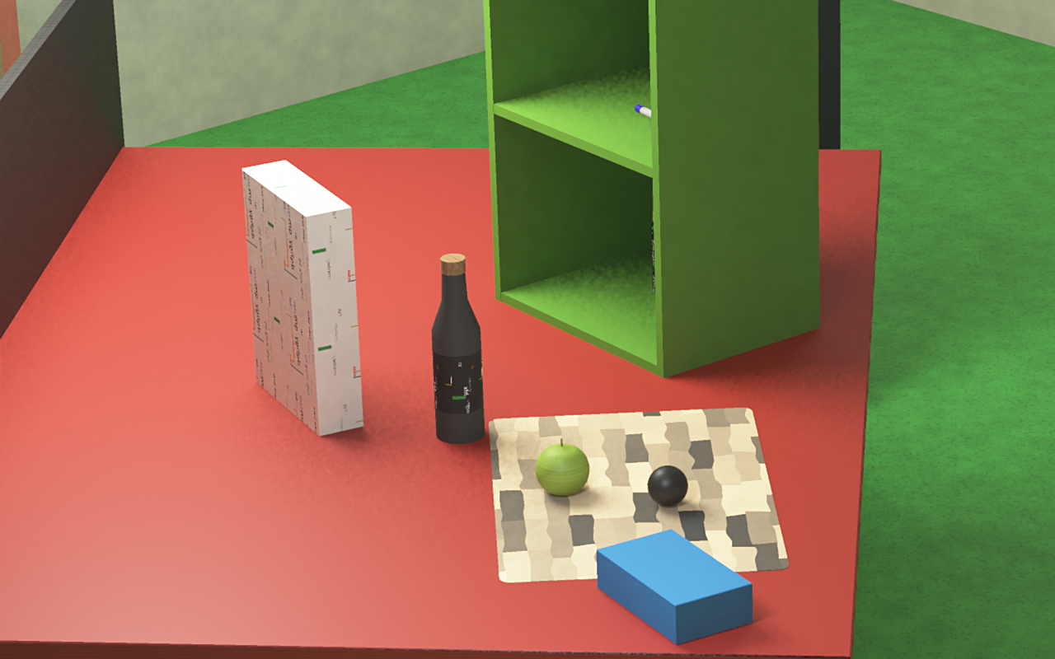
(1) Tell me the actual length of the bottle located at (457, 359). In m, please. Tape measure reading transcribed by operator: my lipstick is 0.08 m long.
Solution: It comes to about 0.24 m.
